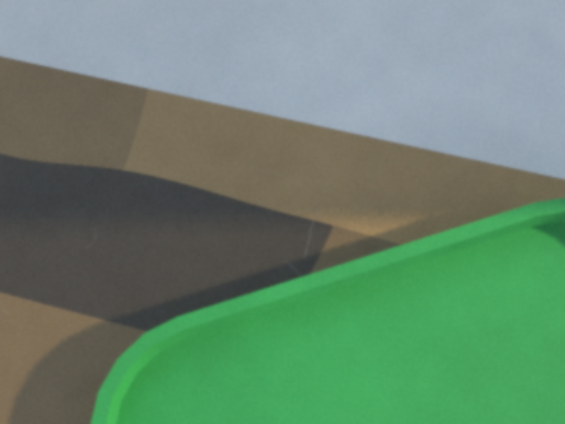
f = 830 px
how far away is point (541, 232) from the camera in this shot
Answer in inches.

9.3 in

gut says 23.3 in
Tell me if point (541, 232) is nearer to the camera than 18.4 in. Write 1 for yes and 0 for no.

1

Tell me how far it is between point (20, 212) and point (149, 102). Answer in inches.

2.1 in

